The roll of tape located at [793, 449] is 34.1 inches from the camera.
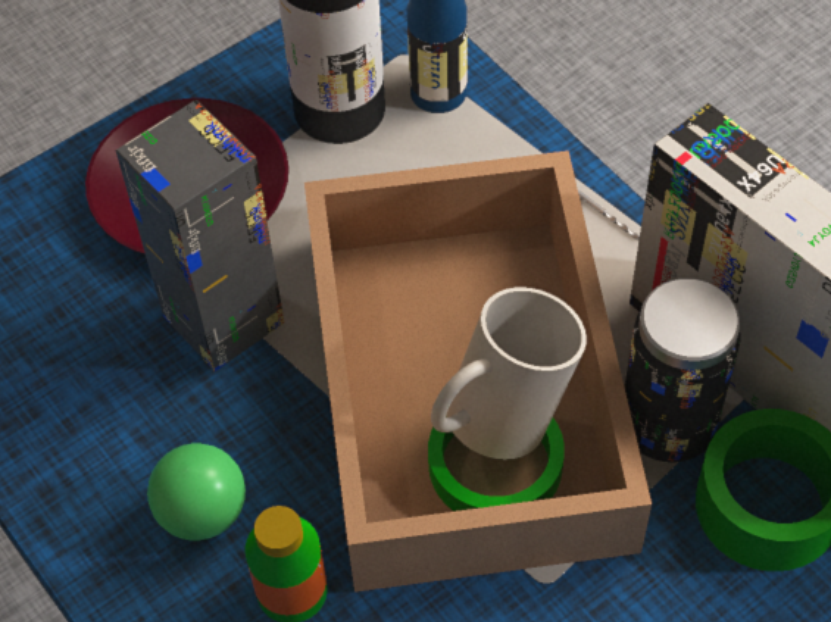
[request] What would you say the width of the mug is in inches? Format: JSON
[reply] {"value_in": 2.1}
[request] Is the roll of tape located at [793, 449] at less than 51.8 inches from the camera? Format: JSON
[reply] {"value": true}
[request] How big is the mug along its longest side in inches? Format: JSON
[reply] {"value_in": 3.5}
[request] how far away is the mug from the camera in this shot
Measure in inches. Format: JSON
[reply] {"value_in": 31.7}
